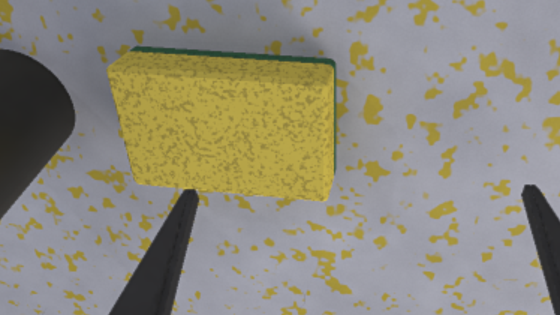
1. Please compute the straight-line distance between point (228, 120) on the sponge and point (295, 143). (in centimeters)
~3.1 cm
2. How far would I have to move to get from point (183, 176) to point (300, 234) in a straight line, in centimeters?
~7.8 cm
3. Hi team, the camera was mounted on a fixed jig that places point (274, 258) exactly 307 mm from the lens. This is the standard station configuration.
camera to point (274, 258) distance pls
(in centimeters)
30.7 cm
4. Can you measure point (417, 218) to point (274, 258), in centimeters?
~9 cm
